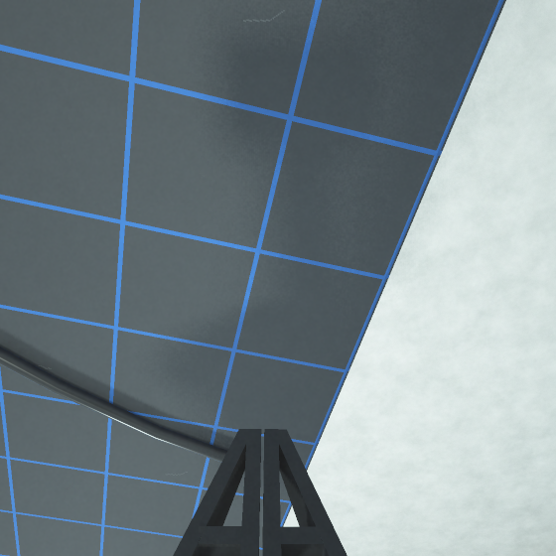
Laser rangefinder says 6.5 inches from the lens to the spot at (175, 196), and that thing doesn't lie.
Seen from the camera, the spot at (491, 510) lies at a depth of 56.5 inches.
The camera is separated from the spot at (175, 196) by 6.5 inches.
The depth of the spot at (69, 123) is 6 inches.
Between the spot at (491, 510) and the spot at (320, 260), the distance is 61.5 inches.
